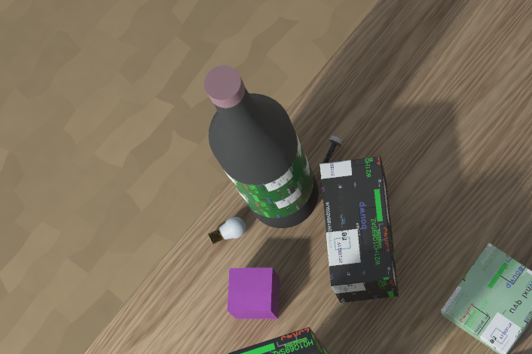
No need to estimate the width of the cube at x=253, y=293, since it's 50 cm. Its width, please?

50 cm can't be right. It looks like about 50 millimeters.

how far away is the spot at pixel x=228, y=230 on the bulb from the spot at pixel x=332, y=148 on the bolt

~141 millimeters

